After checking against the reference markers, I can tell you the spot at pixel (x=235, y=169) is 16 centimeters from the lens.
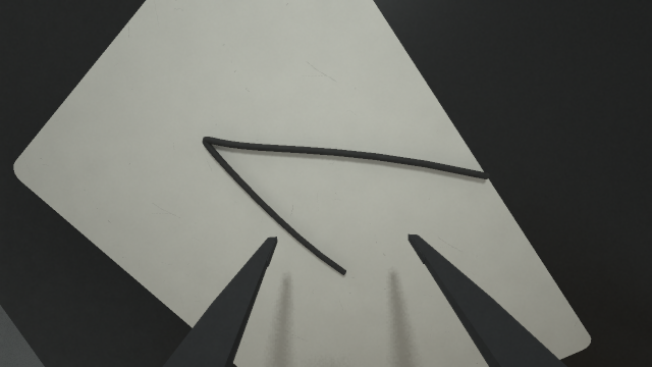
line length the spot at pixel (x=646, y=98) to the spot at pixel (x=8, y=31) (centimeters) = 37.4
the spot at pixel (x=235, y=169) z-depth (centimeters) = 16
